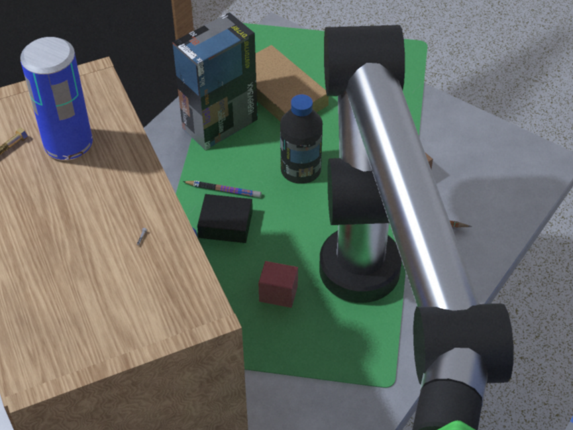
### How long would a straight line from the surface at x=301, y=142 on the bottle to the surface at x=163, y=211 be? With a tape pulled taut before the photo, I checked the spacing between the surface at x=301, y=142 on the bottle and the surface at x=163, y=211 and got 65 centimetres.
I get 65 centimetres.

